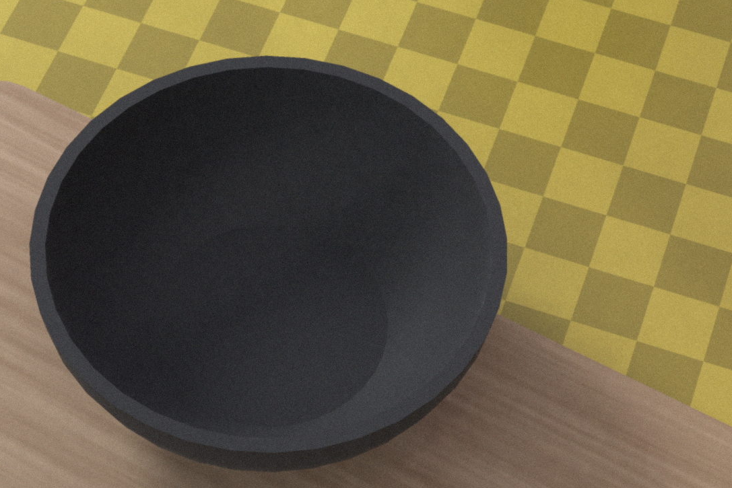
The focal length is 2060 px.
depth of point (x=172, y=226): 429 mm
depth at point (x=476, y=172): 408 mm
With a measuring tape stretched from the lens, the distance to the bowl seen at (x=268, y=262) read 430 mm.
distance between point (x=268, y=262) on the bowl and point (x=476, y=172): 51 mm
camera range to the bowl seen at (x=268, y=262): 430 mm
